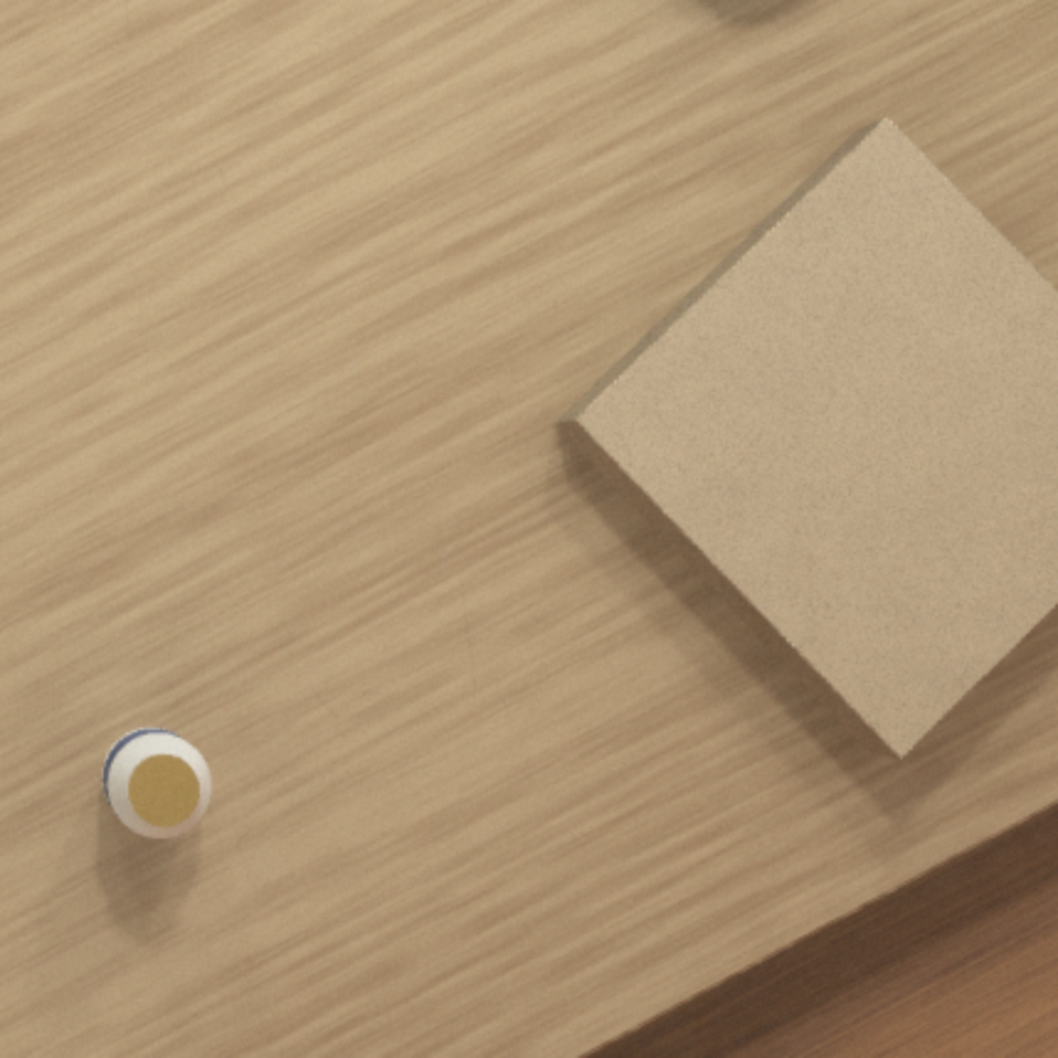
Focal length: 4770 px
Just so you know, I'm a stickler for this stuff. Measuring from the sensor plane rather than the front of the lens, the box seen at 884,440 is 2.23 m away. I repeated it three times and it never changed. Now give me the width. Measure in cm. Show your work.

Distance = 223.0 cm (as stated)
Opposite edges: (716, 268), (1050, 610)
Apparent size = √((1050 − 716)² + (610 − 268)²) = 478 px
Physical size = distance × apparent size ÷ focal length = 223.0 × 478 ÷ 4770 = 22.3 cm
